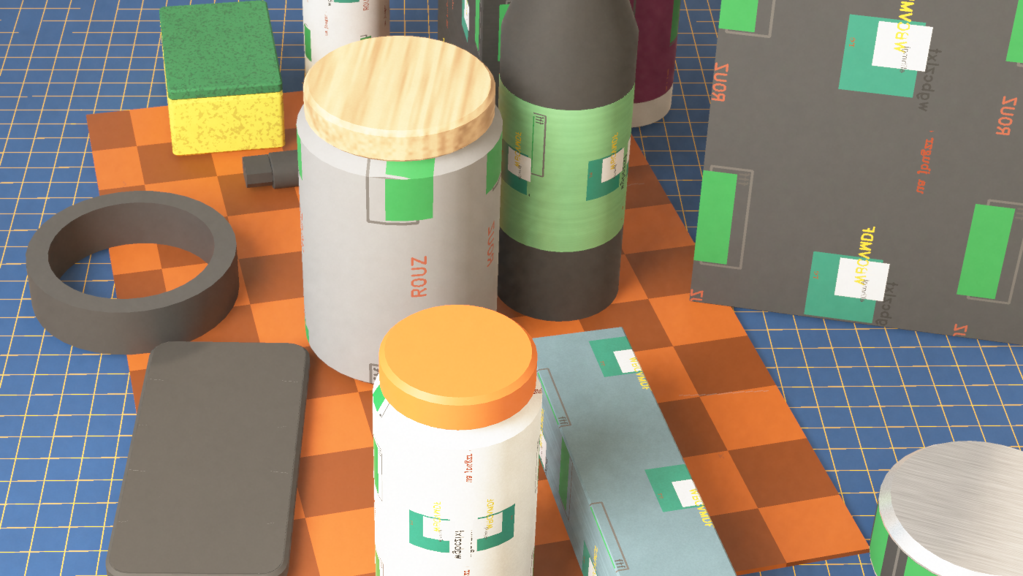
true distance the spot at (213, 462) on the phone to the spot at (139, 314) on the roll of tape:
92 mm
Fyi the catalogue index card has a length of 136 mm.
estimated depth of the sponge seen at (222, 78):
989 mm
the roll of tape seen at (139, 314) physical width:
94 mm
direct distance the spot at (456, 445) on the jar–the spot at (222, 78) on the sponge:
375 mm
